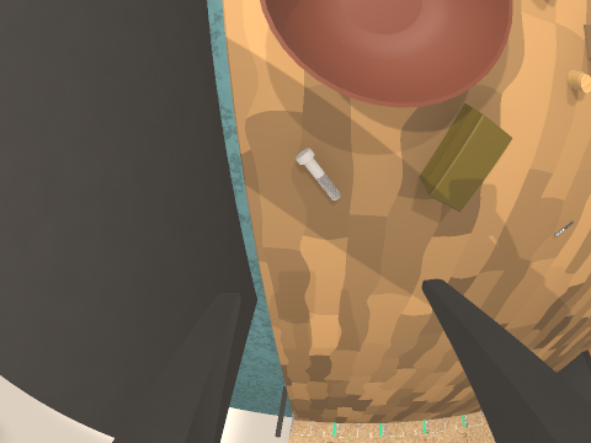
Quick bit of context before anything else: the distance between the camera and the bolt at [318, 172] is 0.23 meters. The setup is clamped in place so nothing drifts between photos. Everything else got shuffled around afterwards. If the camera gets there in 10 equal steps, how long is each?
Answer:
0.023 meters.
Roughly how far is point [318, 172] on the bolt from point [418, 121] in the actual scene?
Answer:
0.097 meters.
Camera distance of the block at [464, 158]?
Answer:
0.177 meters.
